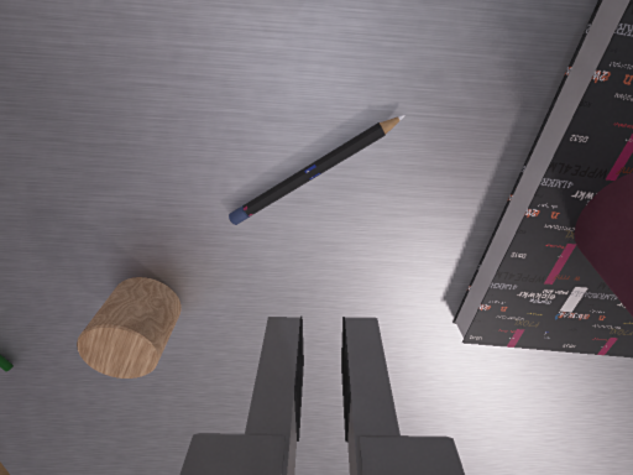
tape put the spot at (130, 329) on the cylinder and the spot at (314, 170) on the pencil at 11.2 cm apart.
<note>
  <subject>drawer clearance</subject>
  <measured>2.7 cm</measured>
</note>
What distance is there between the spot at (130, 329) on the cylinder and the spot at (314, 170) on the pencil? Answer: 11.2 cm.
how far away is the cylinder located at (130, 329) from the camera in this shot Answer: 16 cm.
